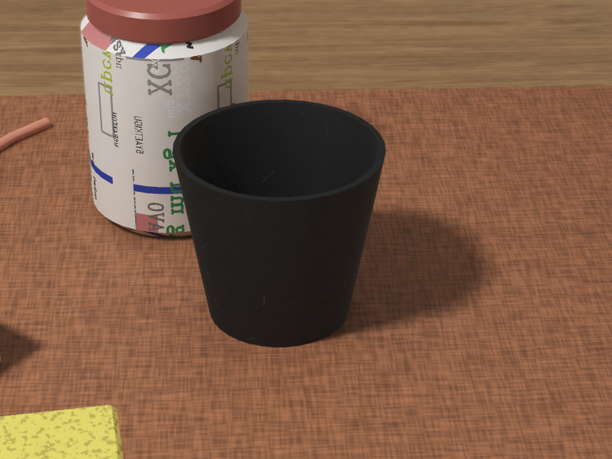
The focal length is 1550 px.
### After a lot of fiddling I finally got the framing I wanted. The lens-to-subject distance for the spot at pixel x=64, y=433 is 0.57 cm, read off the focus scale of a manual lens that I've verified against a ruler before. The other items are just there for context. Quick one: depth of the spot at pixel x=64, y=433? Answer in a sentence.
0.57 cm can't be right. It looks like about 0.568 metres.

